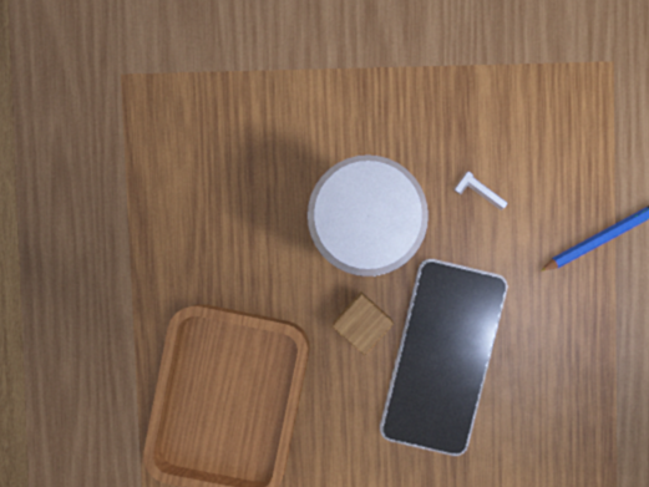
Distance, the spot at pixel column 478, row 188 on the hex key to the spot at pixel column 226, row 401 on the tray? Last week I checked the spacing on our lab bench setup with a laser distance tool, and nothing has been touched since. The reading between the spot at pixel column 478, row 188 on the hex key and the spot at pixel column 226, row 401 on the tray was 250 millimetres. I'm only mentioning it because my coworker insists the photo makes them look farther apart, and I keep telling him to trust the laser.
250 millimetres
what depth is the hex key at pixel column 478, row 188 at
about 316 millimetres
